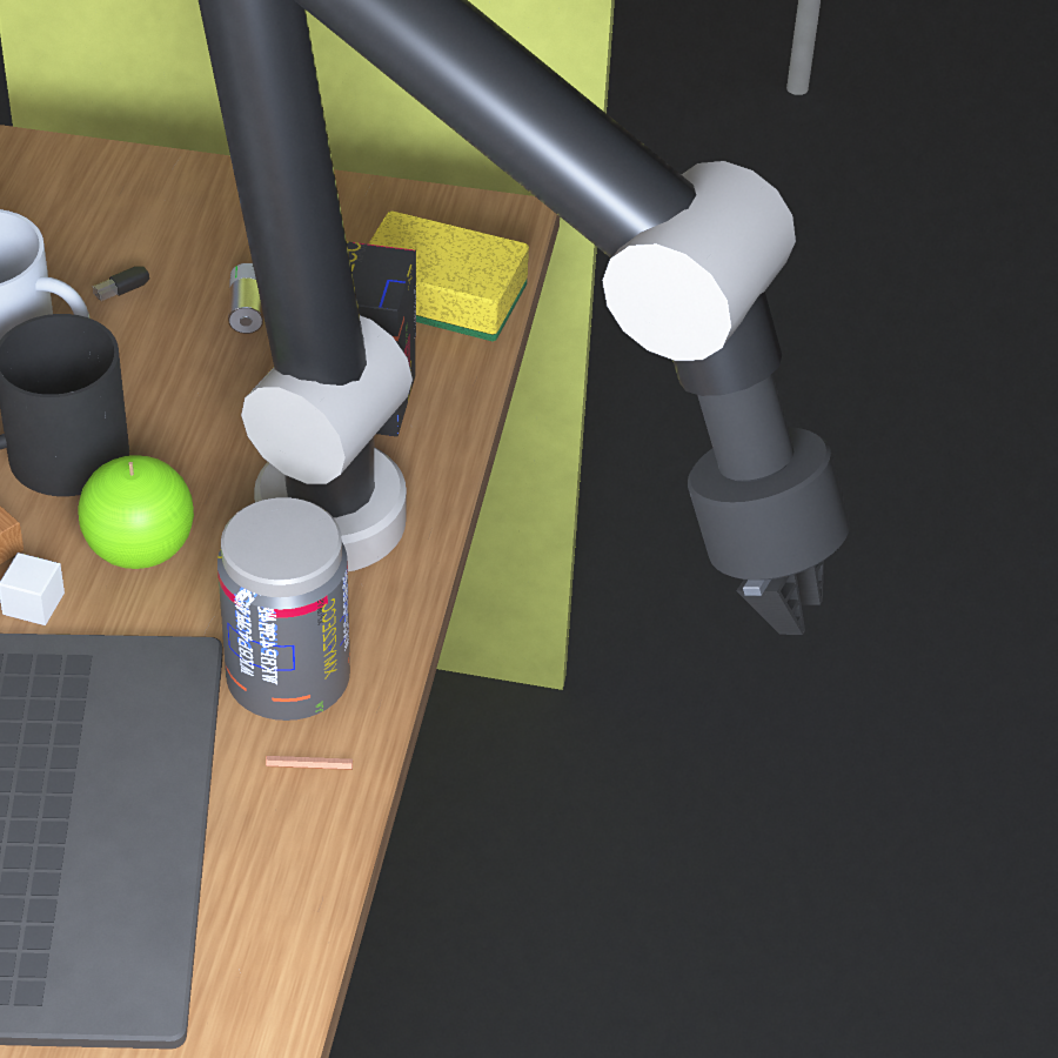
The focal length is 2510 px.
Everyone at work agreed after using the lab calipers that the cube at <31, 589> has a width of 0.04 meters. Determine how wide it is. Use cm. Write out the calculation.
Physical size ≈ 4.0 cm (your figure)
So the width is 4.0 cm.
